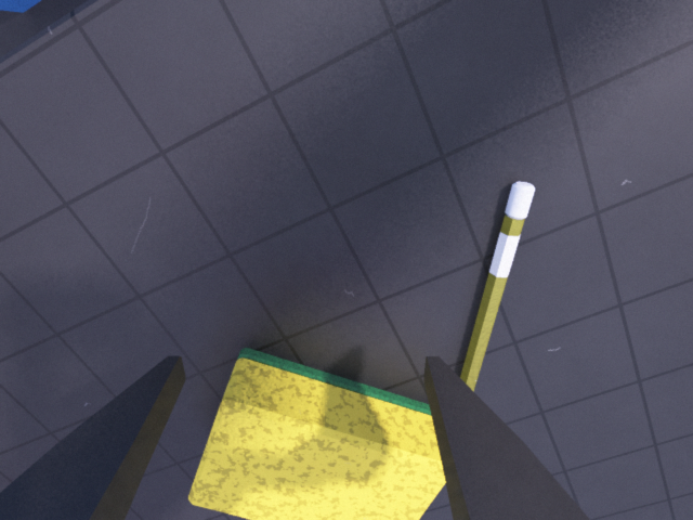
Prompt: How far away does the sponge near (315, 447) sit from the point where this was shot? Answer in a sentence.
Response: The sponge near (315, 447) is at a depth of 6.7 inches.

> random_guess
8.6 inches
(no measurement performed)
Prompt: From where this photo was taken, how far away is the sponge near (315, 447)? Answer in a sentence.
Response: The range from the camera to the sponge near (315, 447) is 6.7 inches.

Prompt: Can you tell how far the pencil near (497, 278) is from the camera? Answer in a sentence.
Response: The range from the camera to the pencil near (497, 278) is 6.6 inches.

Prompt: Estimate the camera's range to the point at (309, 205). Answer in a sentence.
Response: The camera is separated from the point at (309, 205) by 6.4 inches.

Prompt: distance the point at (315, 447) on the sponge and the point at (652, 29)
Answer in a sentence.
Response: A straight line from the point at (315, 447) on the sponge to the point at (652, 29) would be 7.2 inches long.

